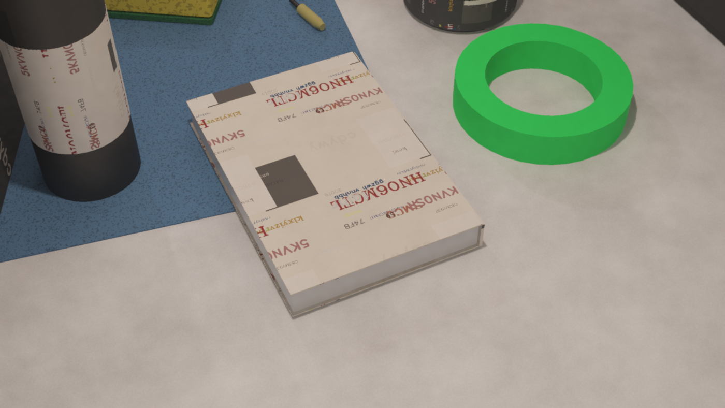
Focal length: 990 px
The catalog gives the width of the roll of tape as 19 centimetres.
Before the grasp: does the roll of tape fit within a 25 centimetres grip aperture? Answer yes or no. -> Yes.
